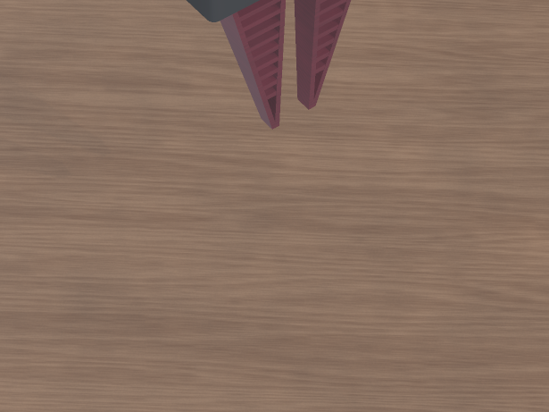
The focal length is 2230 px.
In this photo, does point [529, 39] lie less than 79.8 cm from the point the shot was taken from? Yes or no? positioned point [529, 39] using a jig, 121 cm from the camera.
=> no
